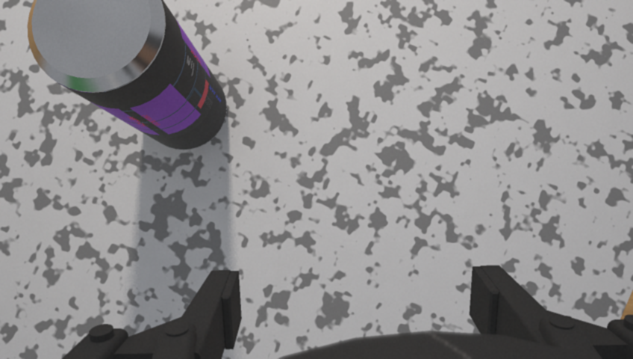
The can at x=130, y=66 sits 7 in from the camera.
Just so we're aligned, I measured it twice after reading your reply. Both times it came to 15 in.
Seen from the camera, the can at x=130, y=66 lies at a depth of 15 in.
